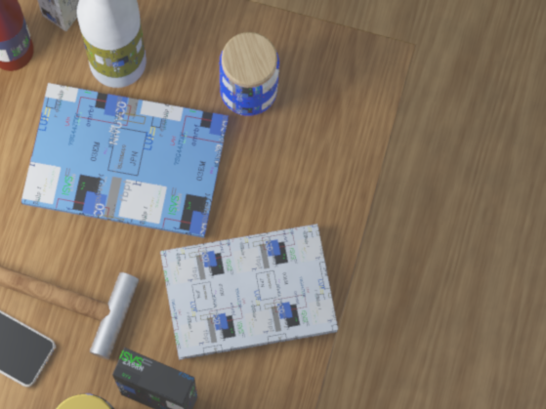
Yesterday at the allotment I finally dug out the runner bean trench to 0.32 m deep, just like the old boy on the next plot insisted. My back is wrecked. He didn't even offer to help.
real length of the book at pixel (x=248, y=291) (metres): 0.21
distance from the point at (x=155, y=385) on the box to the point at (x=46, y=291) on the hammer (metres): 0.25
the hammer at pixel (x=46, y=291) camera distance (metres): 2.22
